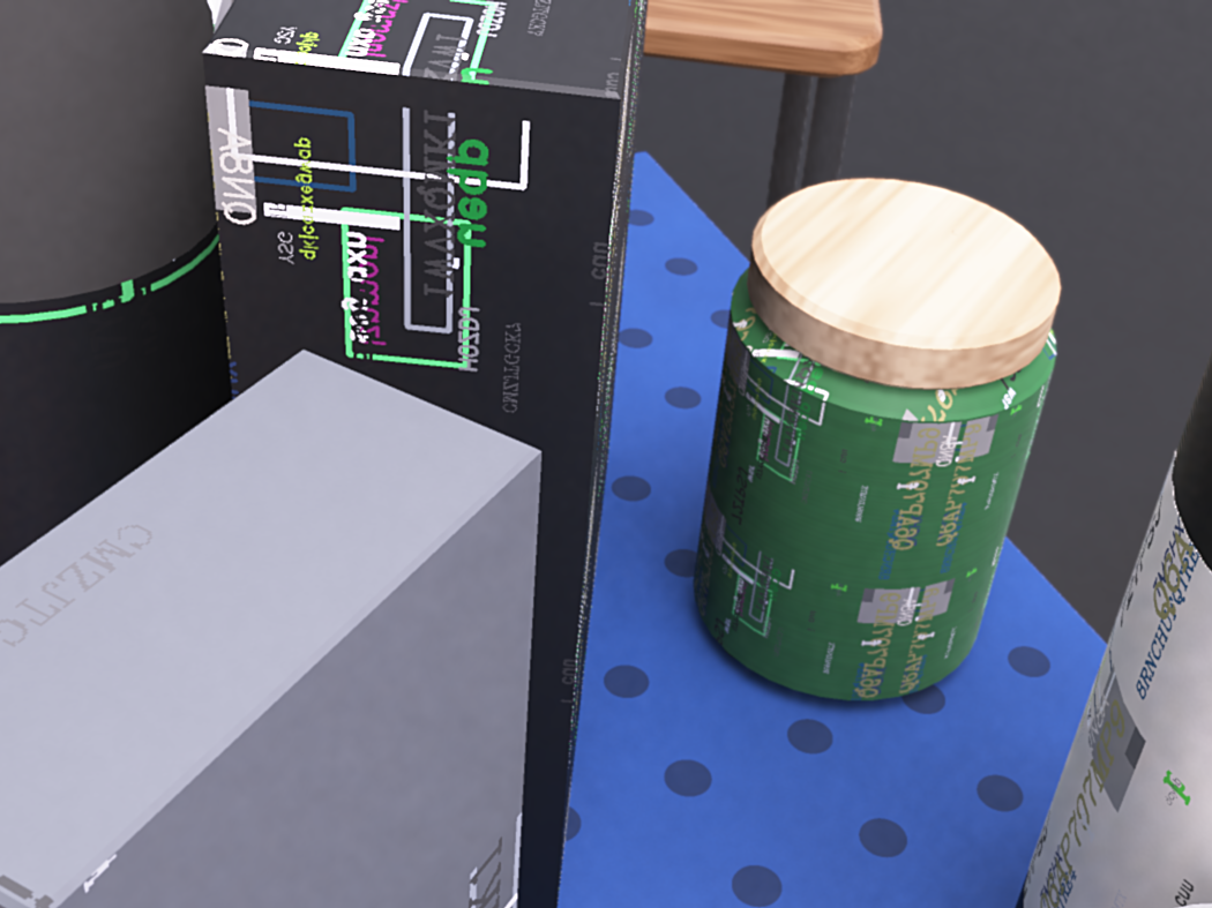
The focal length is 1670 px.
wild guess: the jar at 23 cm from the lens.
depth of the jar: 39 cm
